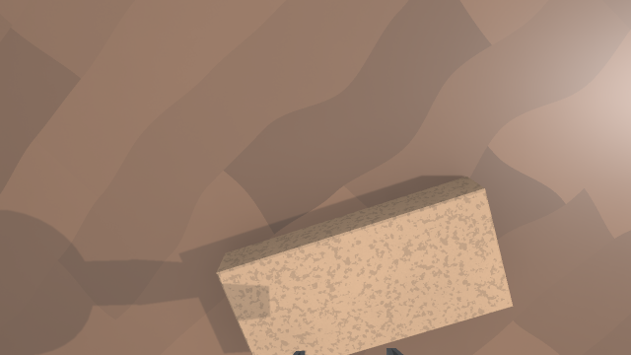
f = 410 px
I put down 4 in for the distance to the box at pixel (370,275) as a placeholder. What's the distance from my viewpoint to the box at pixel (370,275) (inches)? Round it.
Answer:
7 in.
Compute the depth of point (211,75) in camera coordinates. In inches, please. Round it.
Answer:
7 in.
